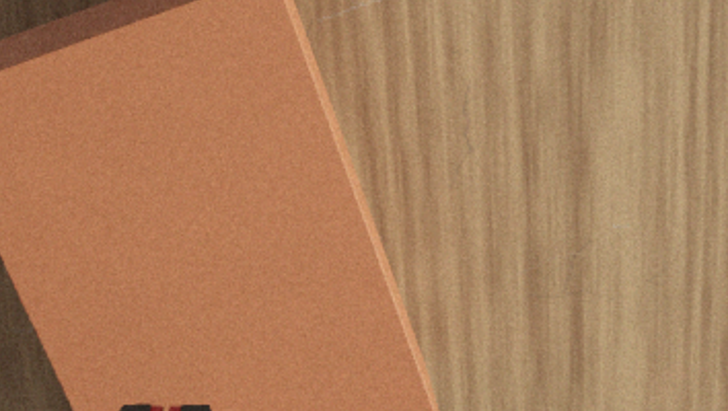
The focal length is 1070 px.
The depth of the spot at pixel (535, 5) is 199 mm.
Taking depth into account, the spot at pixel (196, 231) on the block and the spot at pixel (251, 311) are 17 mm apart.
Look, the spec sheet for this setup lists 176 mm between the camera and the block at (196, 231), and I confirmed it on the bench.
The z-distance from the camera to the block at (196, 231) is 176 mm.
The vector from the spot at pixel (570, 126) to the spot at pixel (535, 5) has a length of 25 mm.
